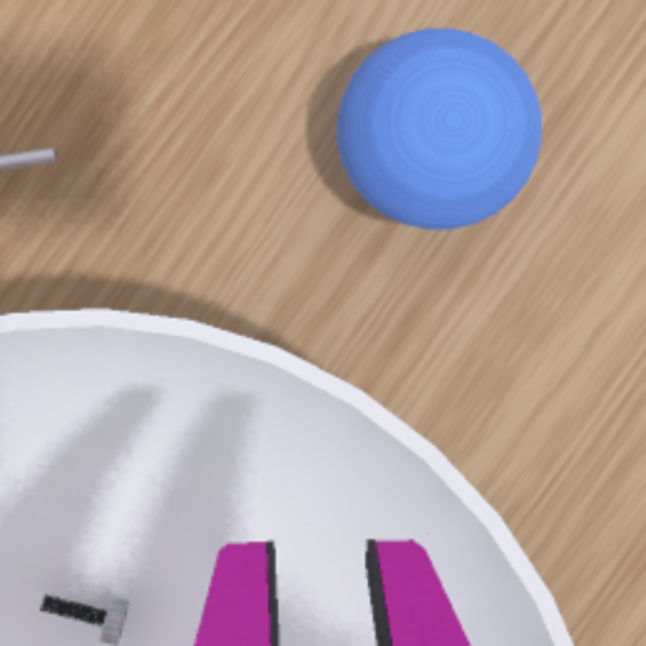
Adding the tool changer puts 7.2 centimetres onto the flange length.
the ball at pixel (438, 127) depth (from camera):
19 centimetres
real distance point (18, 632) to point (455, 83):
15.9 centimetres
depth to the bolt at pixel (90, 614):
23.2 centimetres
